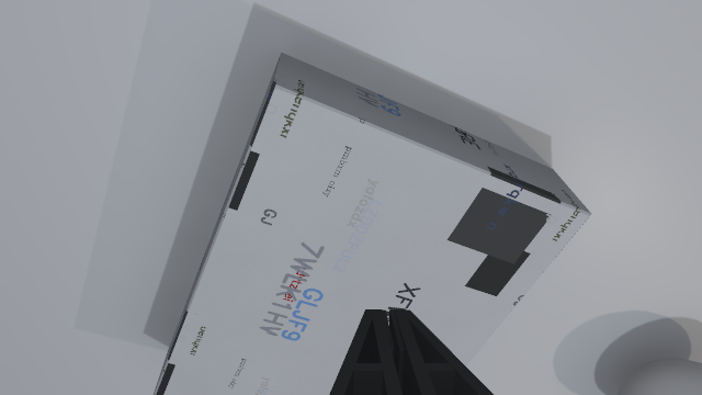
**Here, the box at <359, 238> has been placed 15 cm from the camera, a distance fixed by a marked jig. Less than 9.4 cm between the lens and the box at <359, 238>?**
no

